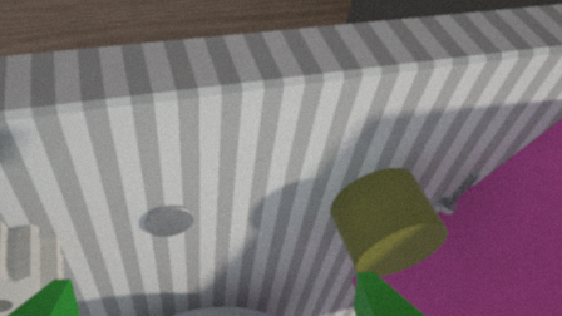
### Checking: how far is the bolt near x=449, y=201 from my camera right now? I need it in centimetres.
Roughly 24.8 cm

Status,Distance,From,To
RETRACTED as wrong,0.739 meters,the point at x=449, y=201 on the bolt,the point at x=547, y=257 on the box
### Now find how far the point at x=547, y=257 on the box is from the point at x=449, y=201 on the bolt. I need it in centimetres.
Roughly 4.9 cm

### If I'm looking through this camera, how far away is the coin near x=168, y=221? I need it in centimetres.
Roughly 19.2 cm

